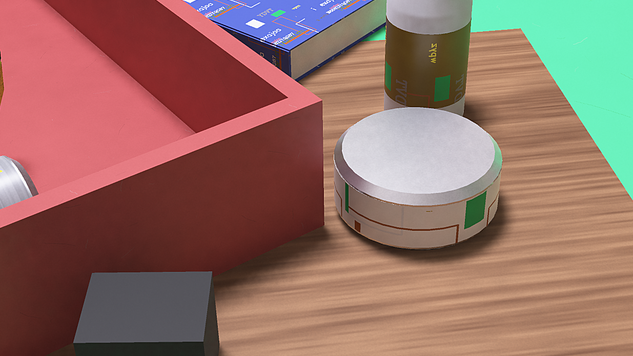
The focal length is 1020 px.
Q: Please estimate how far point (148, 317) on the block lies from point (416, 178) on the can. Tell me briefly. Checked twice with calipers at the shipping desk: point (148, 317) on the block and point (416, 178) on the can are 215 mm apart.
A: Point (148, 317) on the block and point (416, 178) on the can are 215 mm apart.
